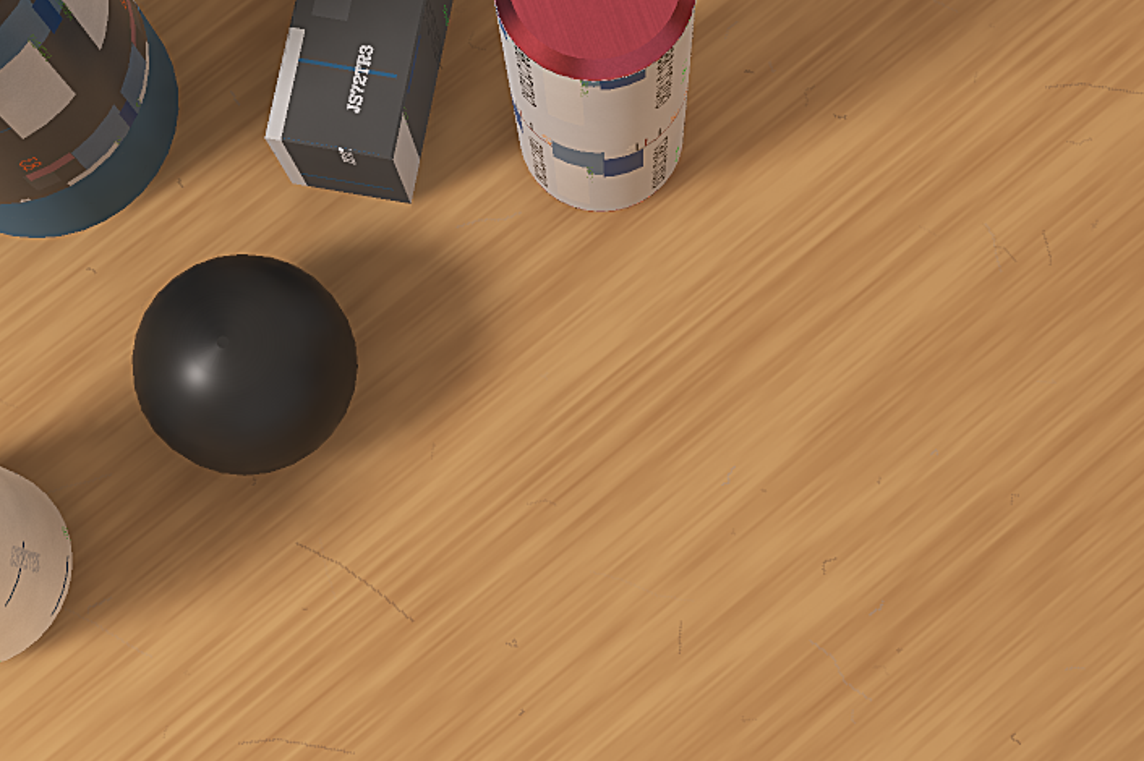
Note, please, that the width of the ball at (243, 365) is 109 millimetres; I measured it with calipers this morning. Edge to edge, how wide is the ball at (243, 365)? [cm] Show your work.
True span ~ 10.9 cm (as stated)
Answer: 10.9 cm
